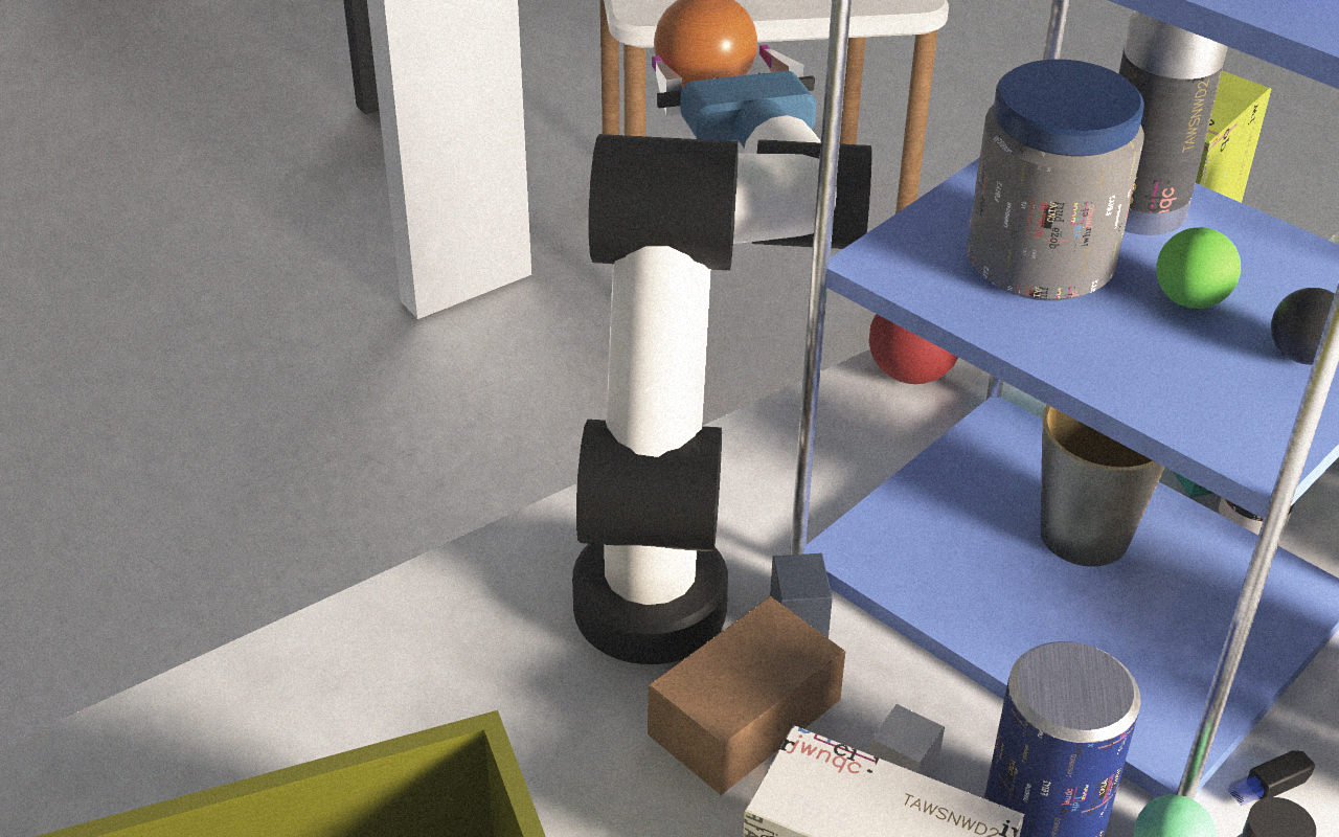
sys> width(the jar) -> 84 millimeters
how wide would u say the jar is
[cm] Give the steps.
Actual size = 8.4 cm (from the question)
Answer: 8.4 cm
